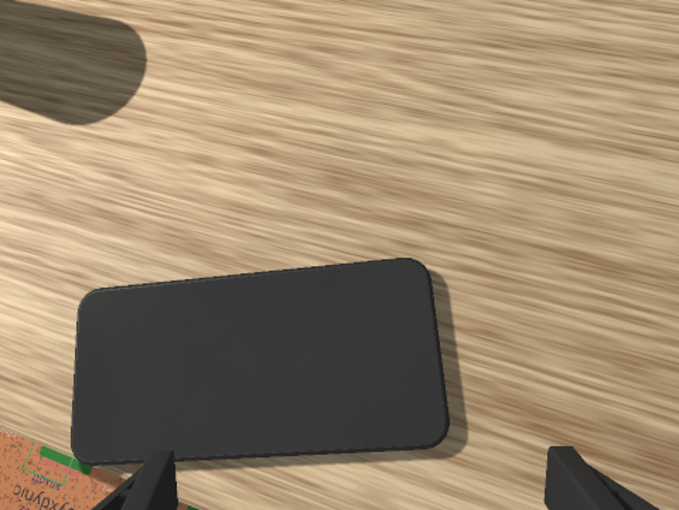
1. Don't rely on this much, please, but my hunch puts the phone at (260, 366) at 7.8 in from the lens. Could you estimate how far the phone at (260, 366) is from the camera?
8.8 in.
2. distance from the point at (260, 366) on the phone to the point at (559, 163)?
5.9 in.
